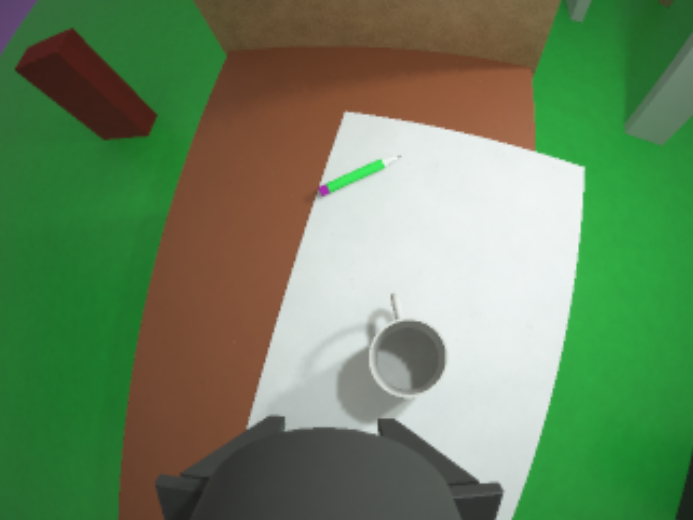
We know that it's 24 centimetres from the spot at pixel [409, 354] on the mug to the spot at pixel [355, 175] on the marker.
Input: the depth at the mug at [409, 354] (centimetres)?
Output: About 44.9 centimetres
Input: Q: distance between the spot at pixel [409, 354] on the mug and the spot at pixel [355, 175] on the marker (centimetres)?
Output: 24 centimetres
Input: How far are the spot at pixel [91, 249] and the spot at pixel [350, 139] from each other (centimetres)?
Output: About 152.9 centimetres
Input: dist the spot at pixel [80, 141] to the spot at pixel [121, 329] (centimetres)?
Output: About 113.9 centimetres
